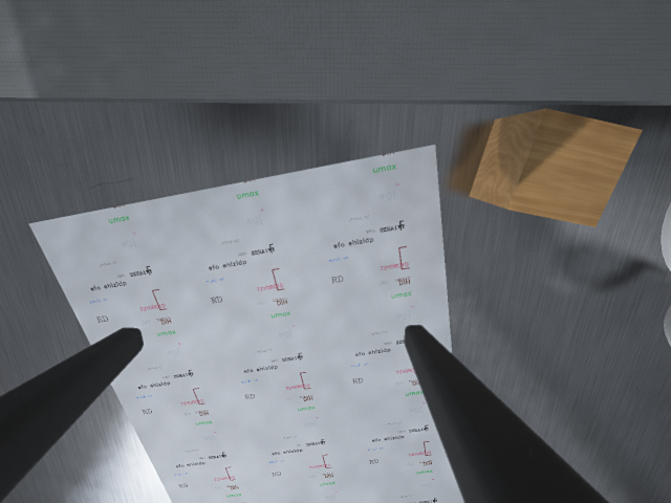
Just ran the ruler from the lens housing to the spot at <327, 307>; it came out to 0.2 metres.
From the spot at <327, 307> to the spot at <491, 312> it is 0.109 metres.
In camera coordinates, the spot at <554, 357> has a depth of 0.211 metres.
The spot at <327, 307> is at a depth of 0.2 metres.
